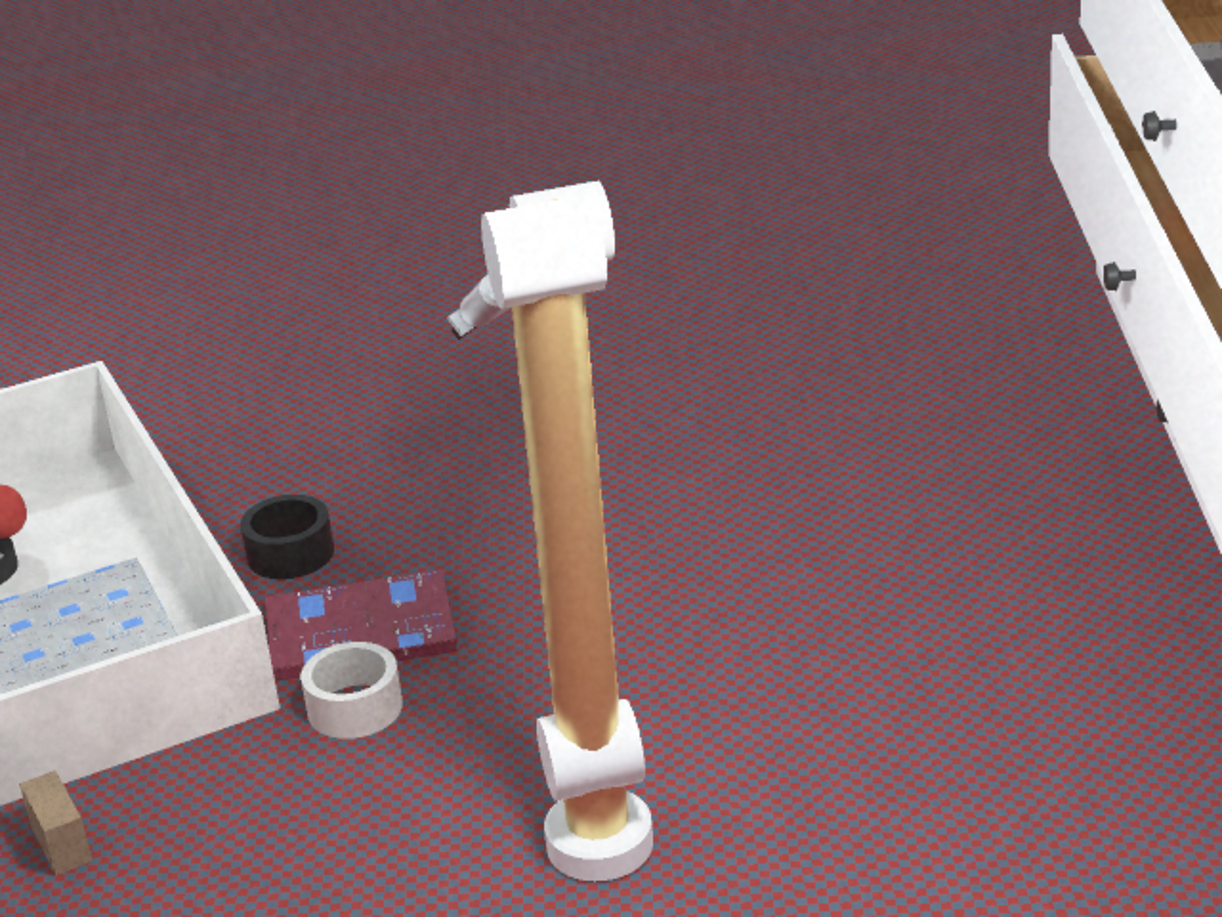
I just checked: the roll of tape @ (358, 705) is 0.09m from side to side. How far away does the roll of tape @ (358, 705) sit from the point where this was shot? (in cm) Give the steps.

Actual size = 9.0 cm, as given
Edge pixels: (306, 697), (398, 682)
Size in the image = √((398 - 306)² + (697 - 682)²) = 93 px
Focal length ≈ 2320 px
Distance from the camera = focal length · actual size / size in the image = 2320 · 9.0 / 93 = 224.5 cm
